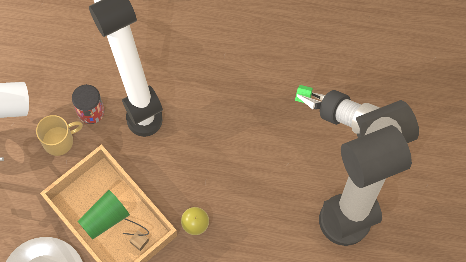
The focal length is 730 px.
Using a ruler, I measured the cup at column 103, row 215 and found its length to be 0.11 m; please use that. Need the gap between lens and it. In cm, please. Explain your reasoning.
True span = 11.0 cm (from the question)
Endpoints: (84, 230), (119, 201)
Apparent span = √((119 - 84)² + (230 - 201)²) = 45 px
Depth = focal length × true span / apparent span = 730 × 11.0 / 45 = 178.4 cm
